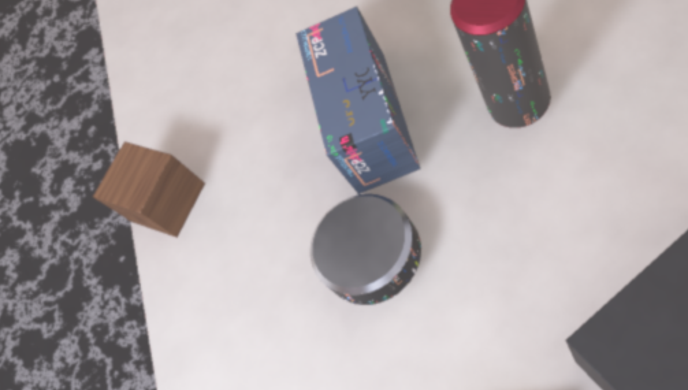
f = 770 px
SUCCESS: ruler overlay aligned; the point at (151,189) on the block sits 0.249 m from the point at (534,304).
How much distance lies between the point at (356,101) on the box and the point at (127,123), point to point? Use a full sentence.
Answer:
Measured in 3D, the distance from the point at (356,101) on the box to the point at (127,123) is 0.219 m.
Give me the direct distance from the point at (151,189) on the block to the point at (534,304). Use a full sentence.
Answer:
In the real scene, the point at (151,189) on the block and the point at (534,304) are separated by 0.249 m, point to point.
